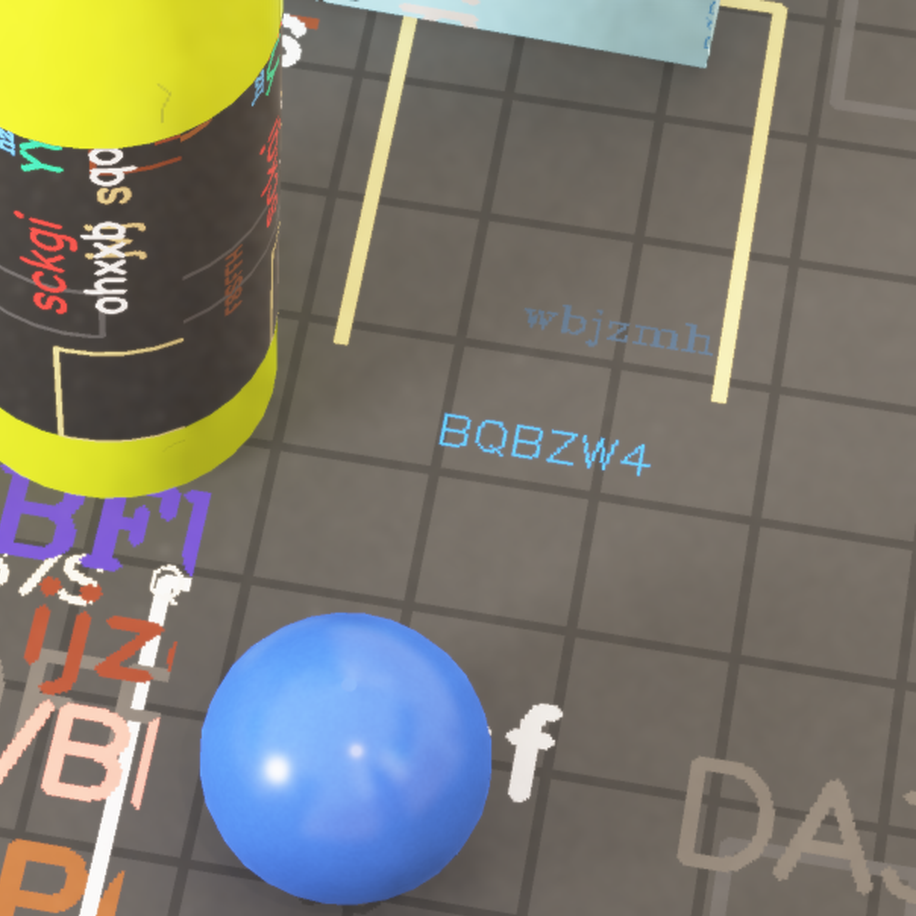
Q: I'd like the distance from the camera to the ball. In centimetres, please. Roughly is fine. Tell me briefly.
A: It's 57 centimetres away.
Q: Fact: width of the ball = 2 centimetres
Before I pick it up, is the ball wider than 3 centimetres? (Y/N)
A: N
